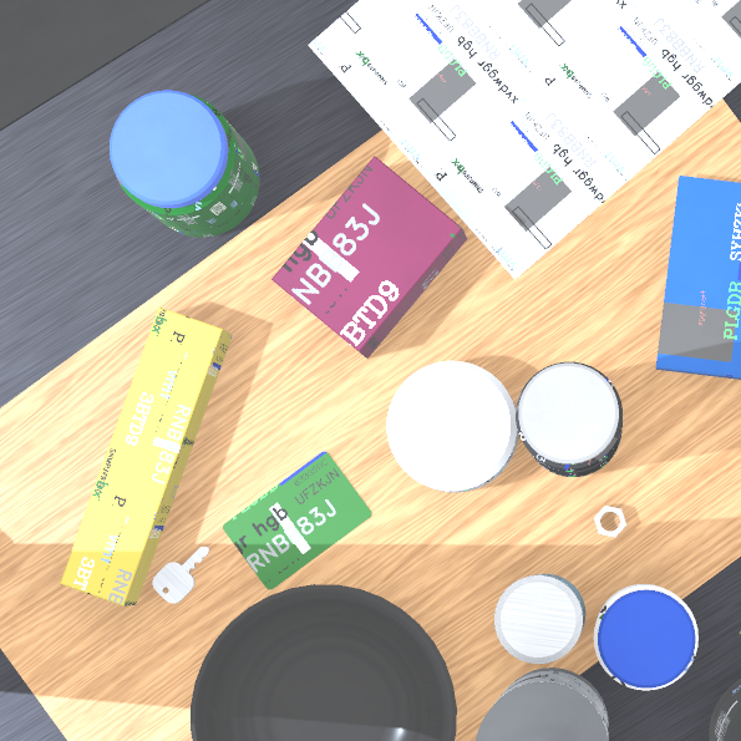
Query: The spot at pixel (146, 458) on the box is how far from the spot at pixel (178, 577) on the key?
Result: Around 0.3 ft.
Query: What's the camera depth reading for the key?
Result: Around 4.3 ft.
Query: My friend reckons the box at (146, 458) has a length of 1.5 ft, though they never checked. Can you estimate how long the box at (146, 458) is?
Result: Around 0.6 ft.
